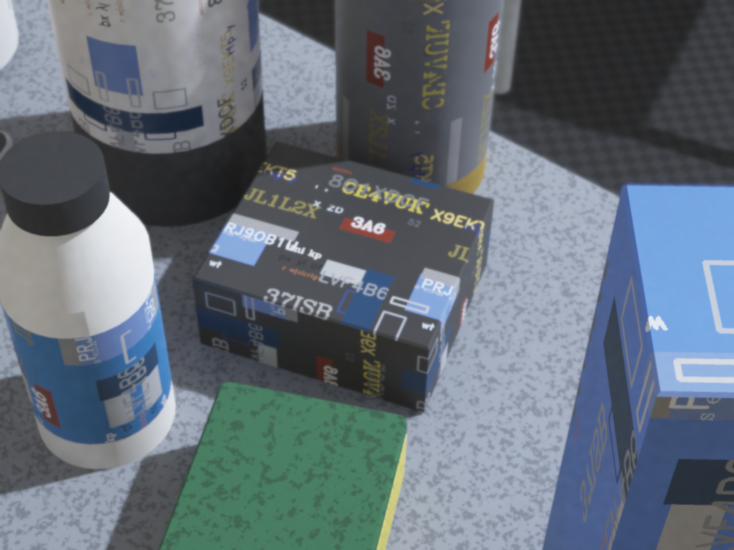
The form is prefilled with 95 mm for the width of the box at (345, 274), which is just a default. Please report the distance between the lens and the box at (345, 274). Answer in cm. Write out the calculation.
Physical size ≈ 9.4 cm
Endpoints: (220, 232), (467, 308)
Apparent size = √((467 - 220)² + (308 - 232)²) = 258 px
Focal length ≈ 1340 px
Distance = focal length · physical size / apparent size = 1340 · 9.4 / 258 = 48.8 cm
